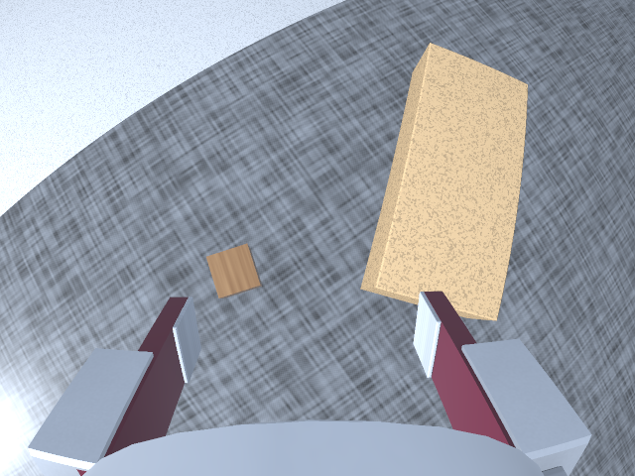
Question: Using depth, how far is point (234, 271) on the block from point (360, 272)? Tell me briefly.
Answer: Around 77mm, point to point.

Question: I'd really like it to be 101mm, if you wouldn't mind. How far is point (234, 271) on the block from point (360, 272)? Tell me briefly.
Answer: Just about 77mm.

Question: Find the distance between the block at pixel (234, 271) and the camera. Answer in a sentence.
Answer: Its depth is about 207mm.

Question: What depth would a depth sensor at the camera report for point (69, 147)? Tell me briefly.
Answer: Roughly 1072mm from the viewpoint.

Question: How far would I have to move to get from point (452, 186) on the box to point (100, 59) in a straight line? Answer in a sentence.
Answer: My estimate is 1368mm.

